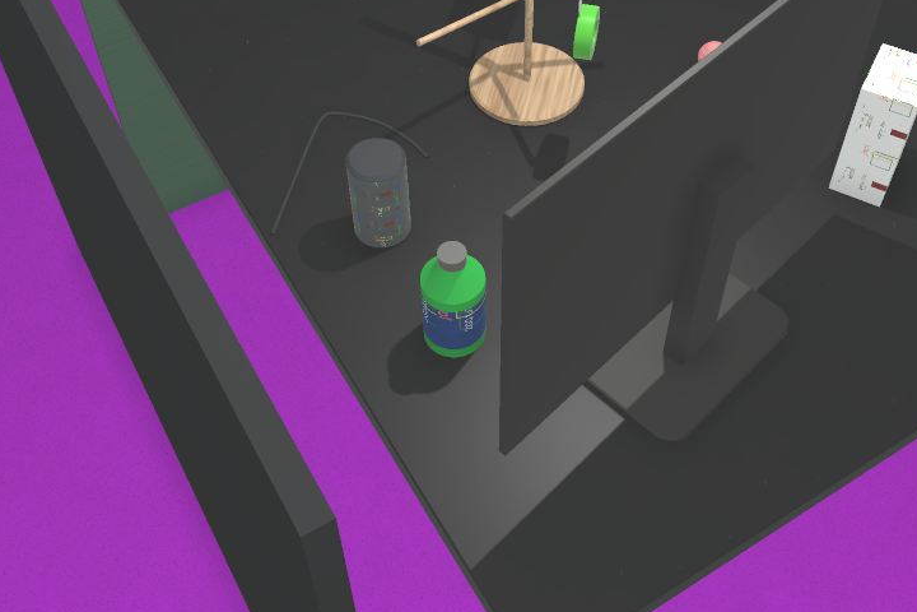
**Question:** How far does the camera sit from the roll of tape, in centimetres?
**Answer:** 126 centimeters

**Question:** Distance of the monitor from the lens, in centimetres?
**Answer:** 104.7 centimeters

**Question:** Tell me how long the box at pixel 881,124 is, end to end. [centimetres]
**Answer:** 18.5 centimeters

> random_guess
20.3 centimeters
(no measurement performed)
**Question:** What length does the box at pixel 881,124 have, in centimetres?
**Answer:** 18.5 centimeters

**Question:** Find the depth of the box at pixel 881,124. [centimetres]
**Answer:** 129.4 centimeters

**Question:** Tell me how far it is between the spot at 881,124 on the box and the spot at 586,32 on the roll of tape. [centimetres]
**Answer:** 35.2 centimeters

